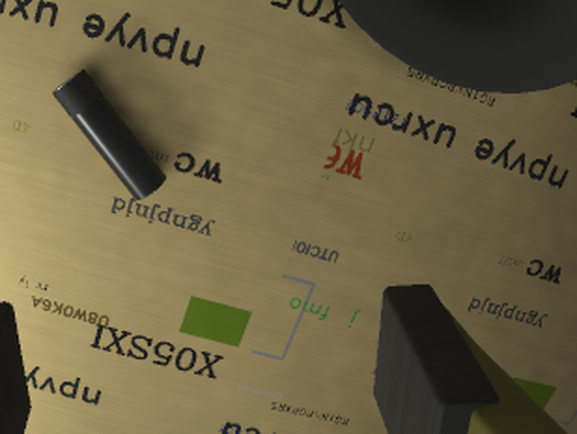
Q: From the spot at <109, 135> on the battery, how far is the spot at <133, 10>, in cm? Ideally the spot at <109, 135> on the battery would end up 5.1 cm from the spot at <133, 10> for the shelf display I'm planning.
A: about 4.5 cm
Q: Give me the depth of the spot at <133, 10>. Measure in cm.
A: about 24.8 cm
